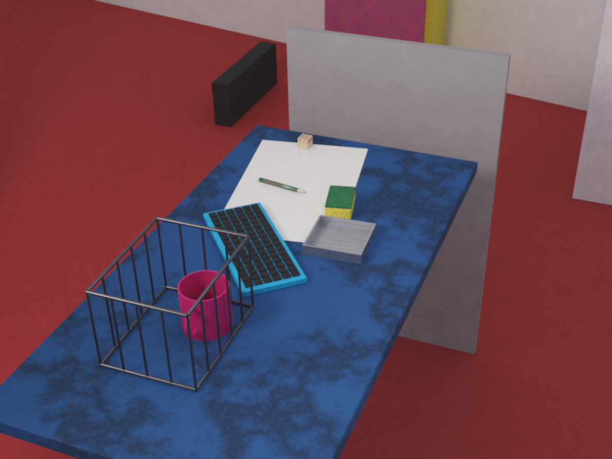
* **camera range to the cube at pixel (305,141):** 2.1 metres
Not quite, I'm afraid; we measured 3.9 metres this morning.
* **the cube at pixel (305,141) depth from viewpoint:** 3.9 metres
